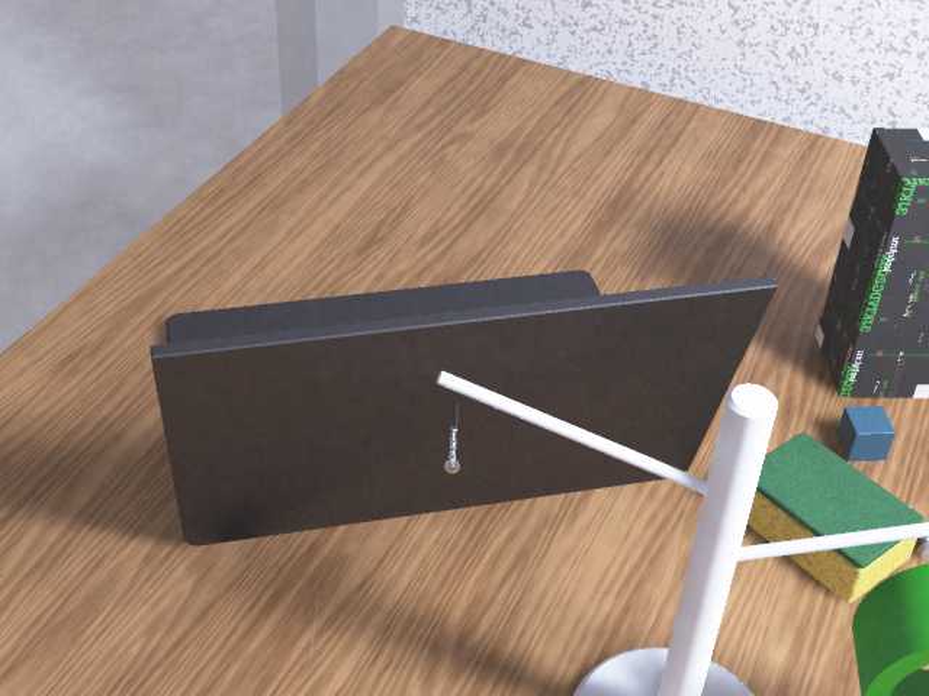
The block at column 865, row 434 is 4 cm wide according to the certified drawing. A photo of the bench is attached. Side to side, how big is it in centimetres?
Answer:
The physical width of the block at column 865, row 434 comes out to 4 cm.
